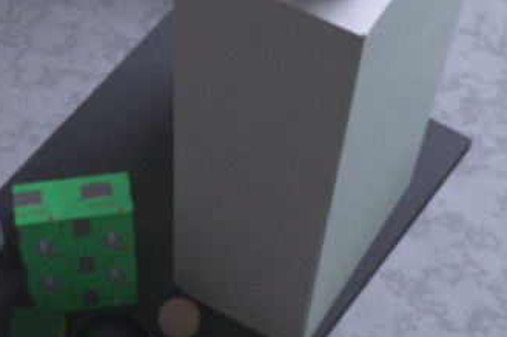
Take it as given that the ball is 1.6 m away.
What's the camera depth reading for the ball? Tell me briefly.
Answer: The ball is at a depth of 1.6 m.
